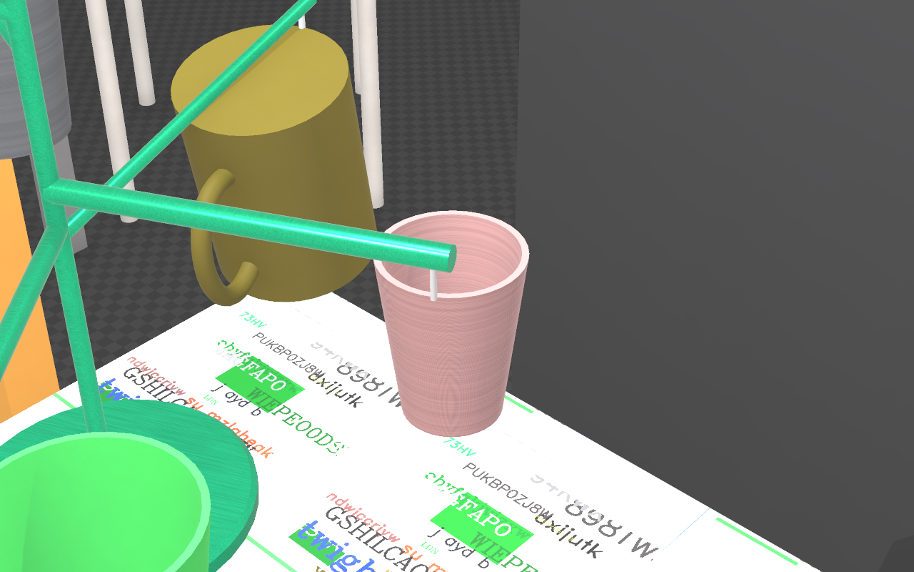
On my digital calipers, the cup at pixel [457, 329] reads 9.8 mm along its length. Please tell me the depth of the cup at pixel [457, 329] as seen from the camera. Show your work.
9.8 mm can't be right, so I'll go by the picture.
Real size ≈ 9.8 cm
Edge pixels: (421, 430), (459, 211)
Size in pixels = sqrt((459 - 421)^2 + (430 - 211)^2) = 222 px
Focal length ≈ 1460 px
Depth = focal length * real size / size in pixels = 1460 * 9.8 / 222 = 64.5 cm
